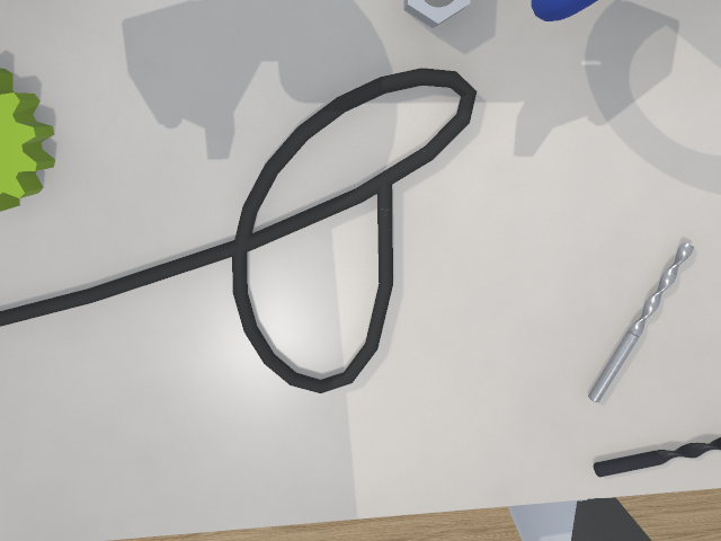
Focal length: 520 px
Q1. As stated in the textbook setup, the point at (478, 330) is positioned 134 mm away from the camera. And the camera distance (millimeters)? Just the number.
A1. 134

